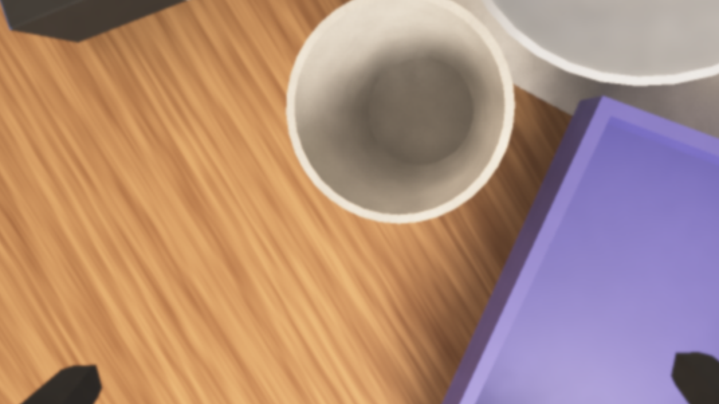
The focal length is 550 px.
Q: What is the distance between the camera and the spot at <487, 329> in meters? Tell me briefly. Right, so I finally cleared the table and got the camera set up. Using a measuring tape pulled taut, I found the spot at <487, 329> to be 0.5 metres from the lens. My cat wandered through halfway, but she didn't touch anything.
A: 0.5 metres, going by the figure you gave.
